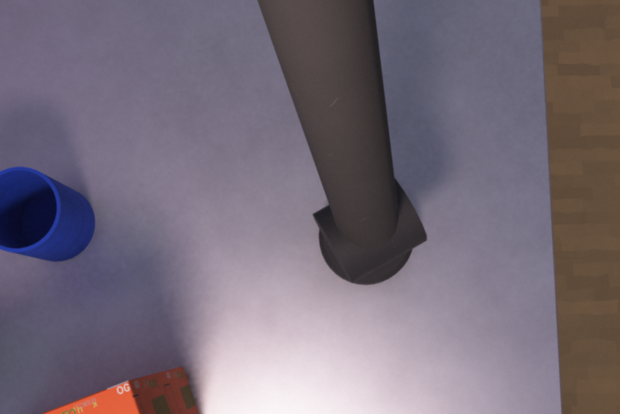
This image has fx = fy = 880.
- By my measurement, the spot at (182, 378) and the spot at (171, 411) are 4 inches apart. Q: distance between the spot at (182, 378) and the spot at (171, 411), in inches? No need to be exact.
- 4 inches
